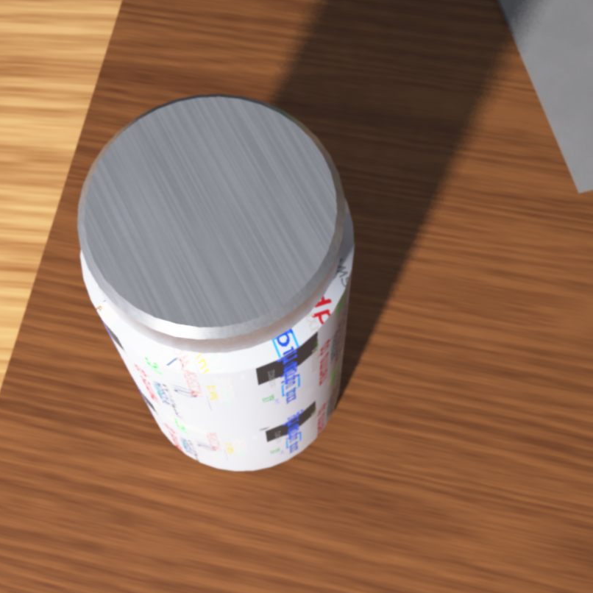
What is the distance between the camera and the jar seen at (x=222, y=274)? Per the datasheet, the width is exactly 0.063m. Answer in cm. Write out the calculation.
Actual size ~ 6.3 cm (given)
Edge pixels: (91, 297), (351, 268)
Apparent size = sqrt((351 - 91)**2 + (297 - 268)**2) = 262 px
Focal length ~ 1100 px
Depth = focal length * actual size / apparent size = 1100 * 6.3 / 262 = 26.5 cm
